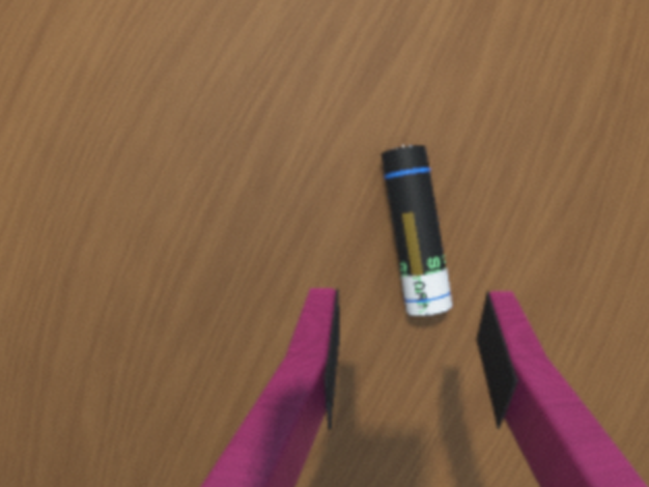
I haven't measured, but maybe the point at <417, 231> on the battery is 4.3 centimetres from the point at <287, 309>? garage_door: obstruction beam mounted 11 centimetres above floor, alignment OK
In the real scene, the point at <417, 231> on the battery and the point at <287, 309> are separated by 6.3 centimetres, point to point.
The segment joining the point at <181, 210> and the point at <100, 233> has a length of 4.2 centimetres.
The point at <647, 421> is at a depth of 18 centimetres.
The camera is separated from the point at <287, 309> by 18 centimetres.
